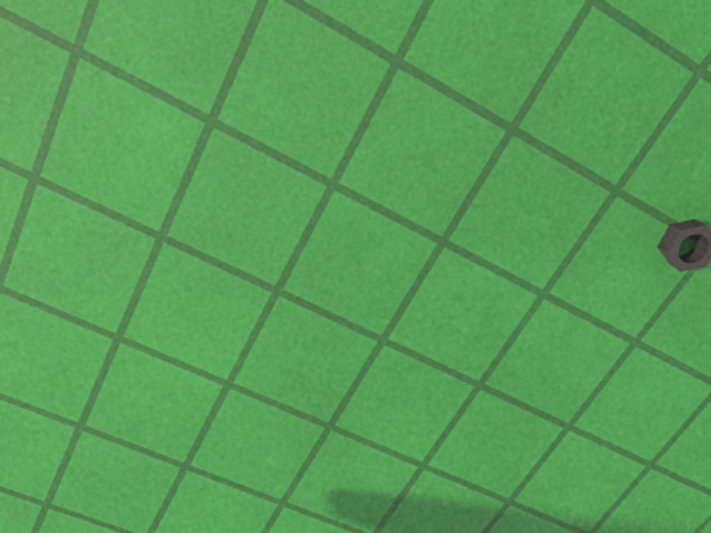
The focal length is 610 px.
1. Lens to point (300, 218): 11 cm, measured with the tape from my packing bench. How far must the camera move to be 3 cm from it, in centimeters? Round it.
8
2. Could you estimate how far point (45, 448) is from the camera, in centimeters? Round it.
13
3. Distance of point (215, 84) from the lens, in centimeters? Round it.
10
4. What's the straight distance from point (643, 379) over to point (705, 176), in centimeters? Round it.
4
